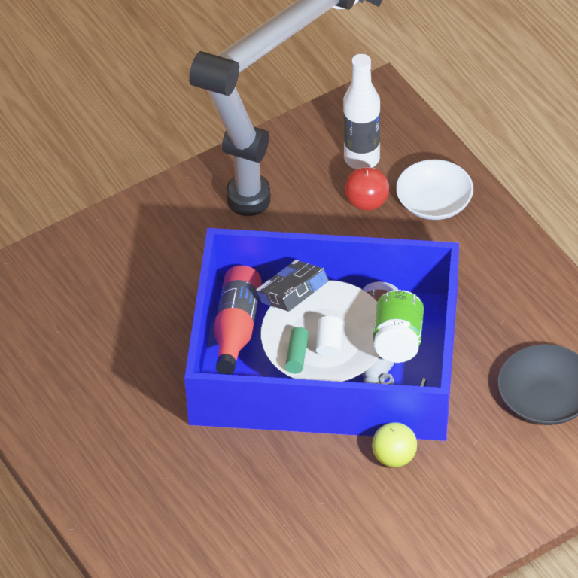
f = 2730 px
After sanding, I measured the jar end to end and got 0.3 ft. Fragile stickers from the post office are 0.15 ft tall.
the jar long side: 0.3 ft
